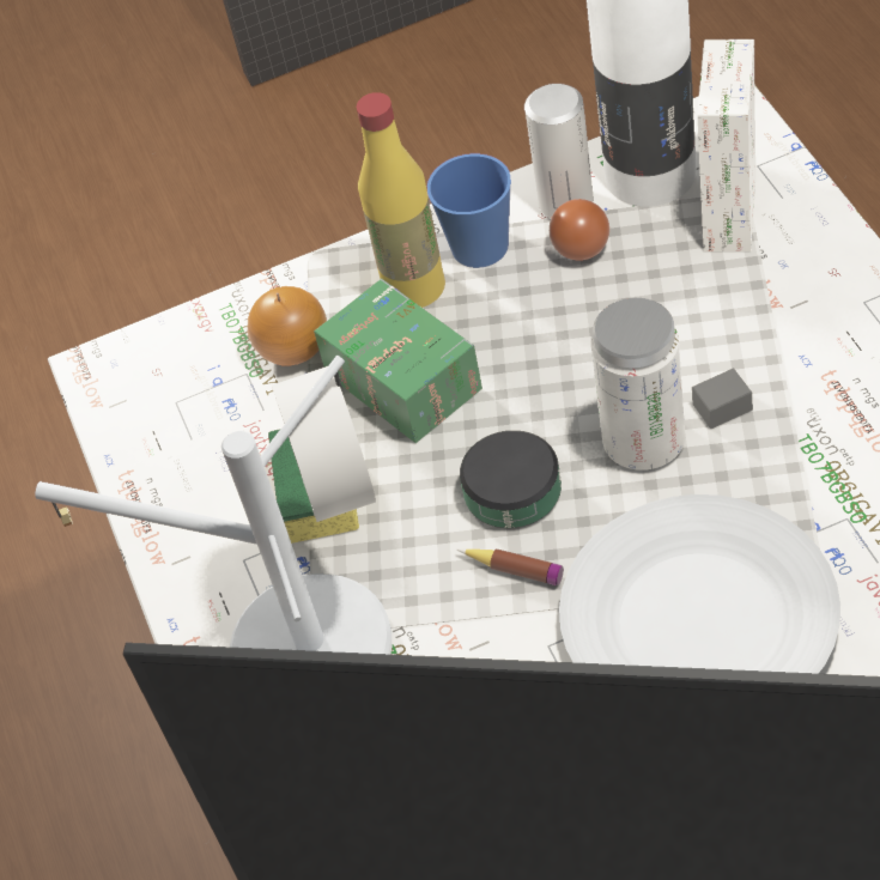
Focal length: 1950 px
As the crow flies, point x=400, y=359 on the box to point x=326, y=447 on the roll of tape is 0.3 m.
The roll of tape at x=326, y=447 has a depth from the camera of 1.4 m.
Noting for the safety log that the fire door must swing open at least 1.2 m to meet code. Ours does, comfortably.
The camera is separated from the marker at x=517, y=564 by 1.6 m.
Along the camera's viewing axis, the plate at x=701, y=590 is 1.6 m out.
